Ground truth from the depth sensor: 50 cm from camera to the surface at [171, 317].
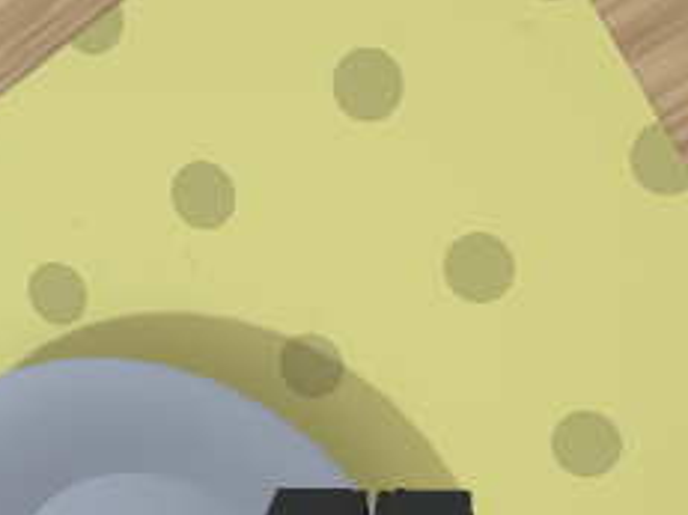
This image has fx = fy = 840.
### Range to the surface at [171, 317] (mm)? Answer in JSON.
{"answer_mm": 500}

